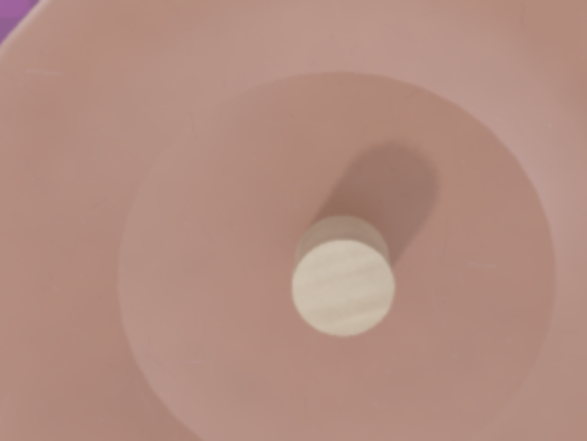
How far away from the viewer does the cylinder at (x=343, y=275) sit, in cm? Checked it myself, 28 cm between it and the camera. 28 cm.
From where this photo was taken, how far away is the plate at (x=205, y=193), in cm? 30.2 cm.
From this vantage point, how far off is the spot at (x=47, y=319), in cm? 31 cm.
